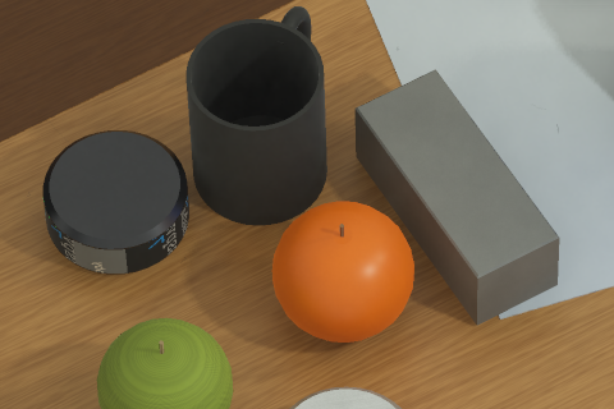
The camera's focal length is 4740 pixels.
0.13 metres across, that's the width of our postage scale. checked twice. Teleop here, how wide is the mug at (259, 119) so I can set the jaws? About 0.08 metres.
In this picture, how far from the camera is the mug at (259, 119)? About 2.85 metres.
